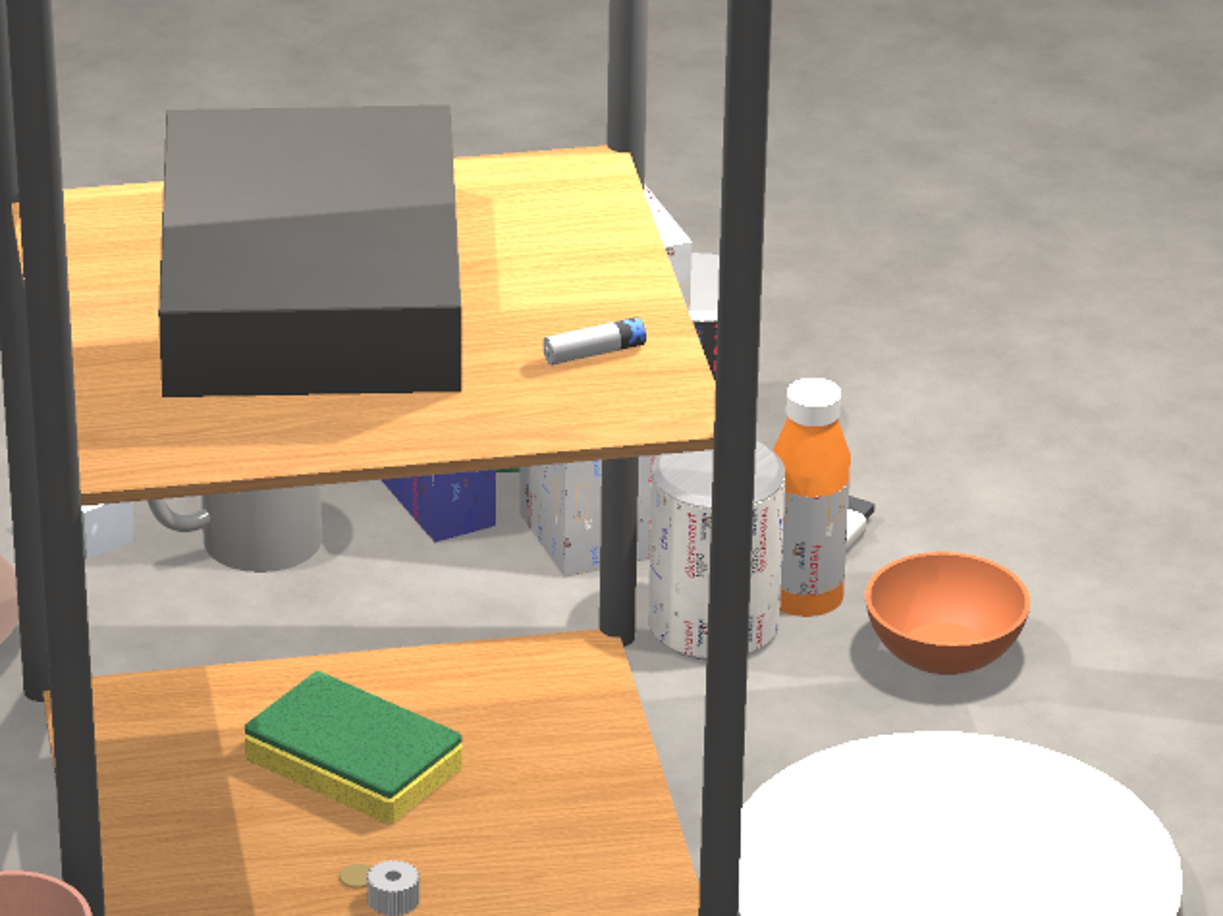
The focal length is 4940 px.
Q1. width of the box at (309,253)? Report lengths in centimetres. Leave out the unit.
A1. 15

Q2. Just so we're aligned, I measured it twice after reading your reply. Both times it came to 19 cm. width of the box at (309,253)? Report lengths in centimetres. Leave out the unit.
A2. 19

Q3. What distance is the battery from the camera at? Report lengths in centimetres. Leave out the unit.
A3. 316

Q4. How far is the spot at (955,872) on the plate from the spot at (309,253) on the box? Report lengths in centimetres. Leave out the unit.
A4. 65

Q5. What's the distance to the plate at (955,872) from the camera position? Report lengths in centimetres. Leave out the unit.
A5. 340

